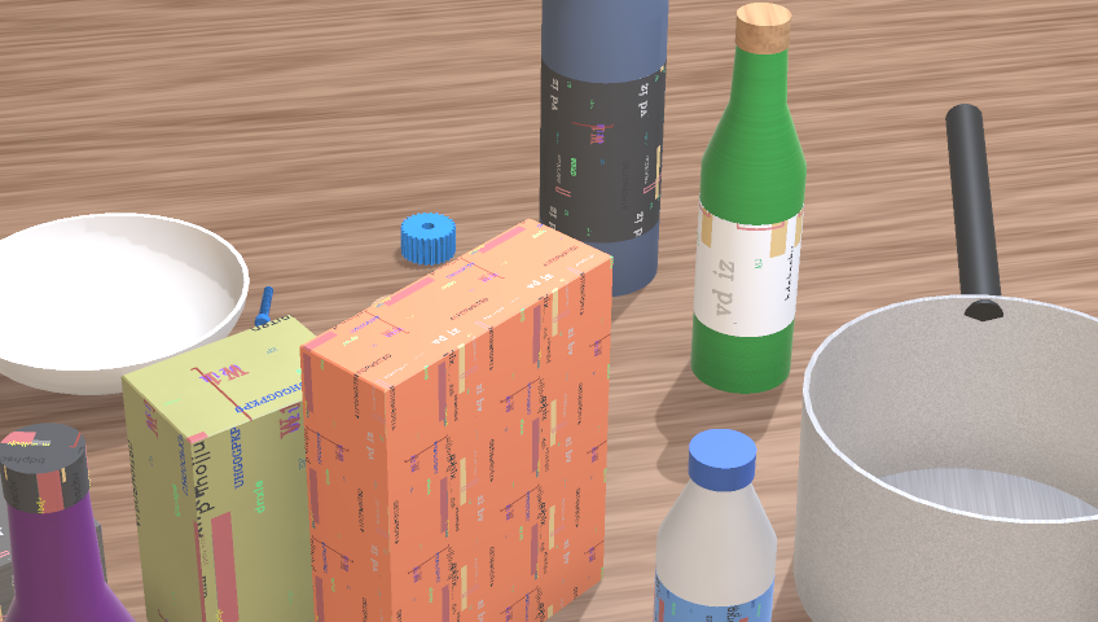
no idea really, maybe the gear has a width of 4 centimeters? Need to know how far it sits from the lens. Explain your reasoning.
True span: about 3.4 cm
Edges: (402, 239), (455, 239)
Span in pixels = 455 - 402 = 53 px
Focal length: about 2320 px
Depth = focal length * true span / span in pixels = 2320 * 3.4 / 53 = 148.8 cm
